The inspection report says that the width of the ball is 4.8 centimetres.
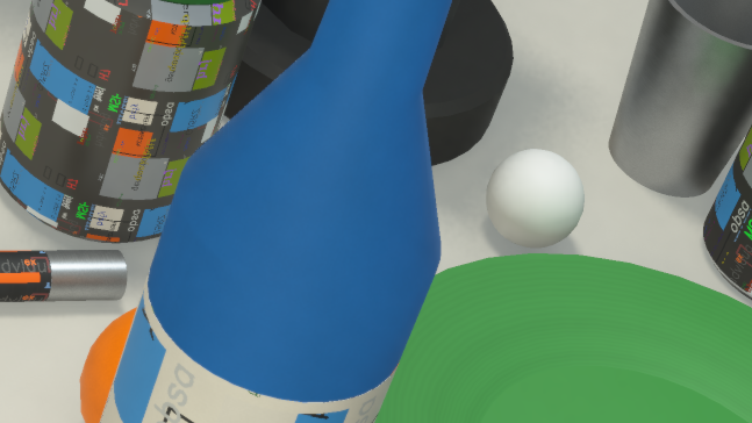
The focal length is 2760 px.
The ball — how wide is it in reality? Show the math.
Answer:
Physical size ≈ 4.8 cm, as given
Answer: 4.8 cm
